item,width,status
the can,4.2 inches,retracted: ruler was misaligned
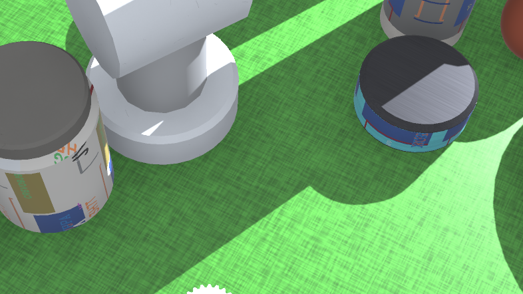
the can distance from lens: 21.8 inches.
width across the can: 3.3 inches.
